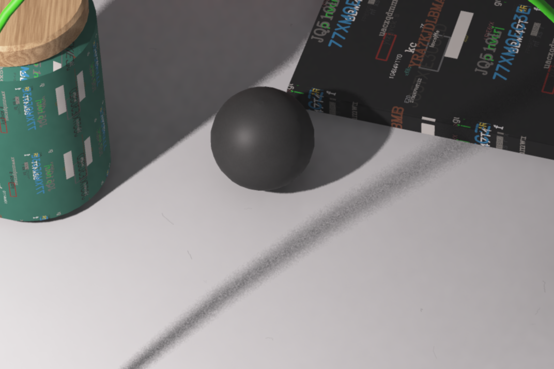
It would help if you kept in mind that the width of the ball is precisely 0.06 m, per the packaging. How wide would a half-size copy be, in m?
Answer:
0.03 m
